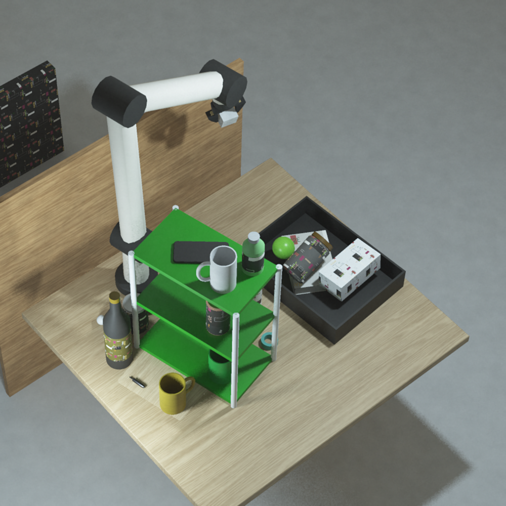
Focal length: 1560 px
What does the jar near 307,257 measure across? 0.08 meters.
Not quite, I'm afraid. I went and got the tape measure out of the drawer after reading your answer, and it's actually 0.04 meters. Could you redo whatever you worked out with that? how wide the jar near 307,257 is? 0.04 meters.
